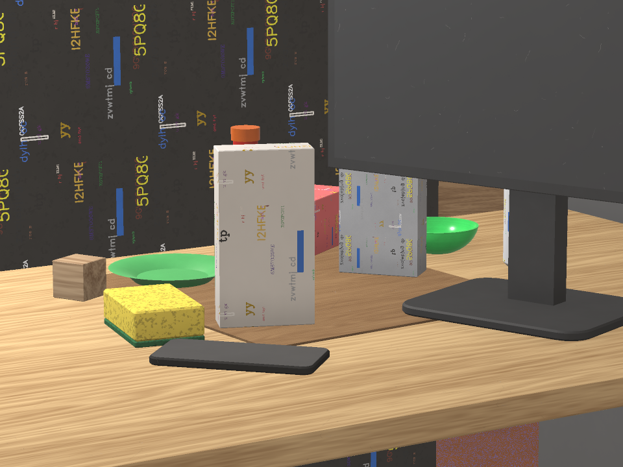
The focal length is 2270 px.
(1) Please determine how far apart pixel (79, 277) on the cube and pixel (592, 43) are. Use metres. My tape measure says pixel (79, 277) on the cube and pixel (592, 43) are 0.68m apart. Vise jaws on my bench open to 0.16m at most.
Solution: 0.68m
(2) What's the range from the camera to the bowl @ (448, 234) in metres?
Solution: 2.98m
